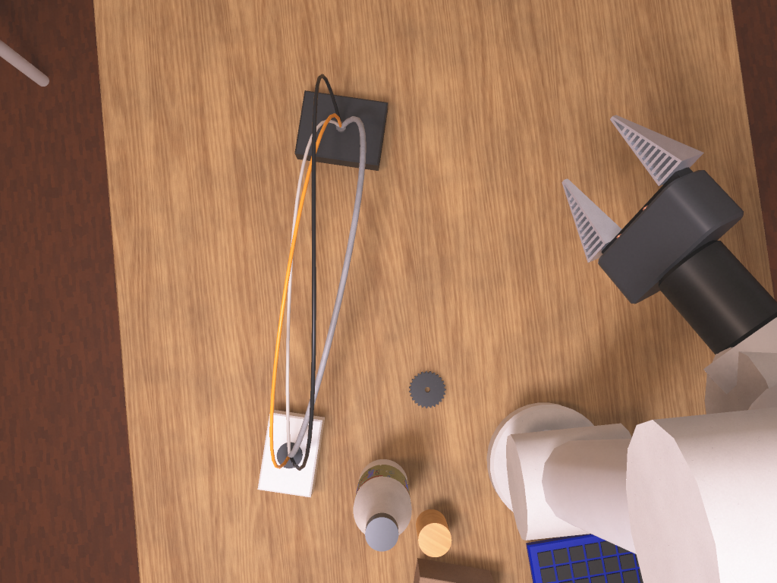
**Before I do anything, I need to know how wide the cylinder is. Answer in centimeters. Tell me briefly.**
Just about 3.5 cm.

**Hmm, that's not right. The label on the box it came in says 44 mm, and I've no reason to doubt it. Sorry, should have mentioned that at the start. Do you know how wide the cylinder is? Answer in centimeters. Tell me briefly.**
4.4 cm wide.

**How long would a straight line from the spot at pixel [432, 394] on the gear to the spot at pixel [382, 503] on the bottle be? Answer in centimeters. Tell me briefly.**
Straight line: 25.9 cm.

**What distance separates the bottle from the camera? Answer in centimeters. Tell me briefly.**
88.7 cm from the camera.

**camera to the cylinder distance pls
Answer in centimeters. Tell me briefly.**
The camera is 102.4 cm from the cylinder.

